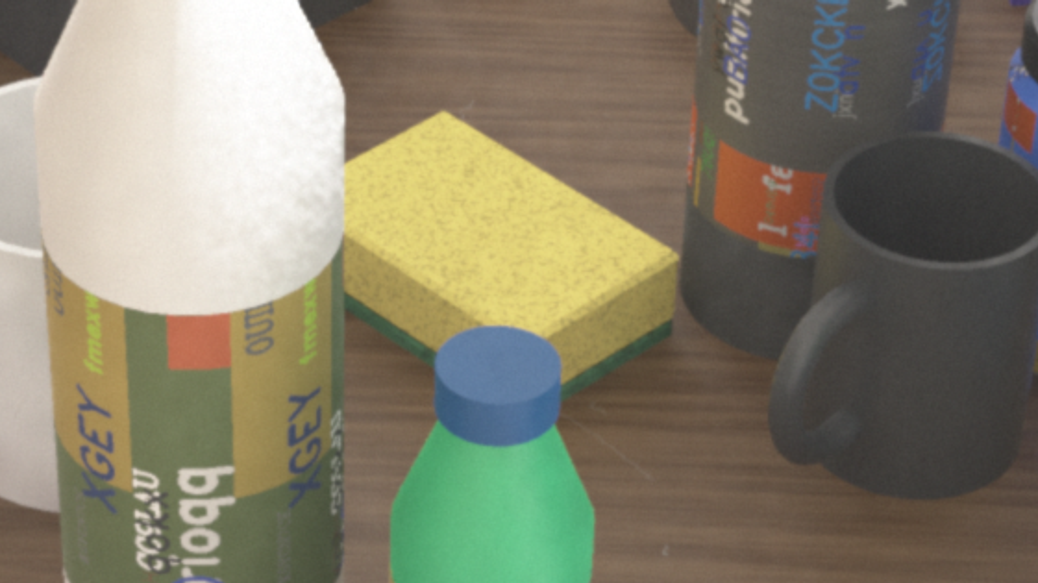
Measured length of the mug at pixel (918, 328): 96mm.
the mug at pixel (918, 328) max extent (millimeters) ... 96
